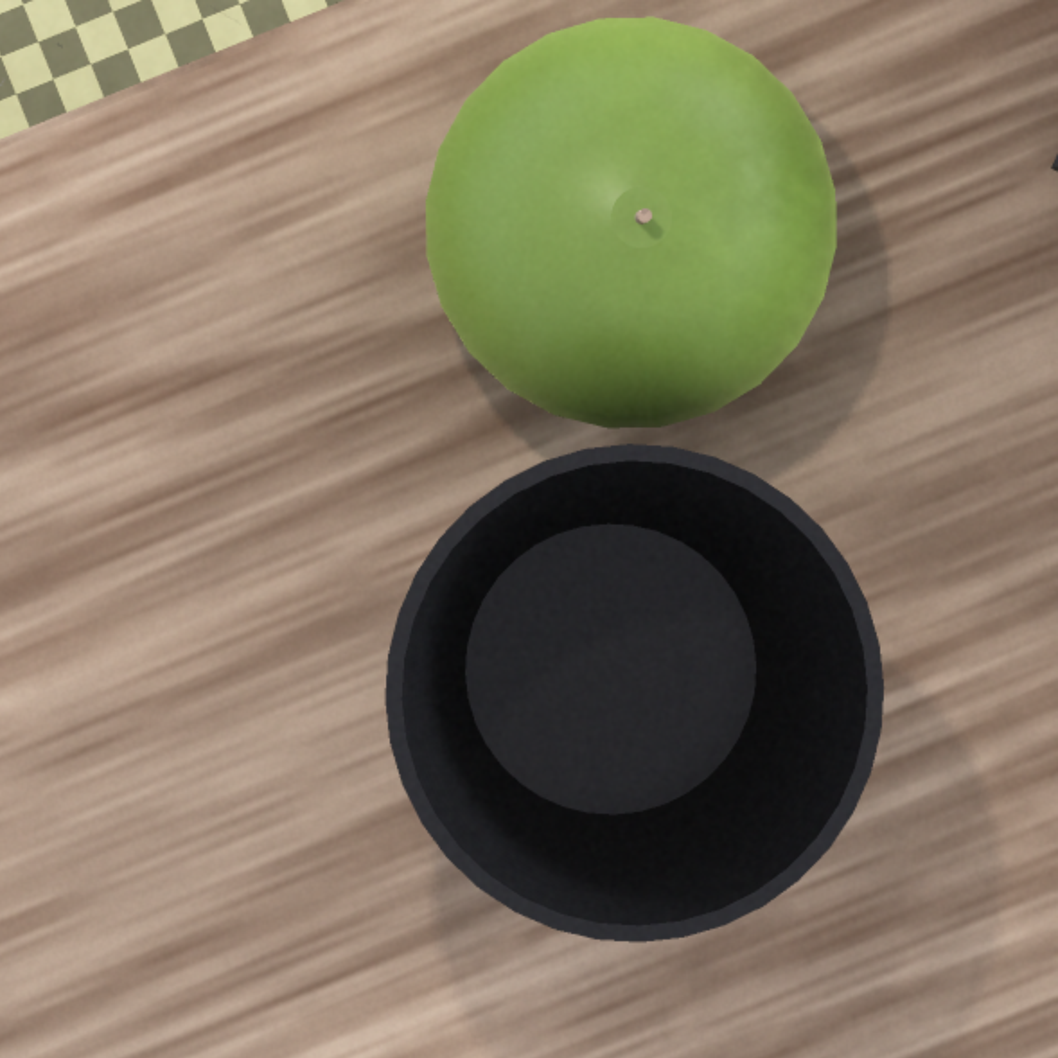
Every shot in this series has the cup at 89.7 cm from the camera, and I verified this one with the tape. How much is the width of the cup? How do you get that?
Depth: about 89.7 cm (as stated)
Opposite edges: (412, 804), (855, 582)
Apparent size = sqrt((855 - 412)^2 + (804 - 582)^2) = 496 px
Focal length: about 5000 px
Real size = depth * apparent size / focal length = 89.7 * 496 / 5000 = 8.9 cm
